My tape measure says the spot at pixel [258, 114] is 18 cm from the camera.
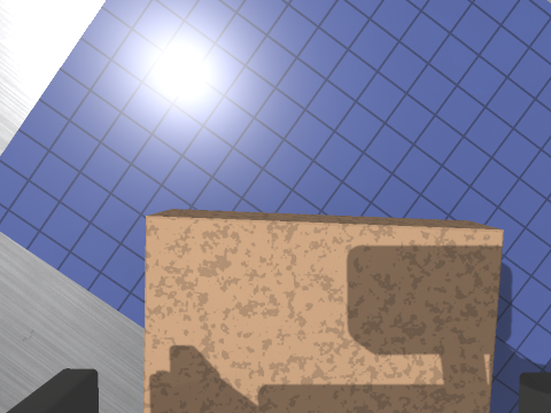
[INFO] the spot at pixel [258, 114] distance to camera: 18 cm
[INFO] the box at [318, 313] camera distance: 15 cm
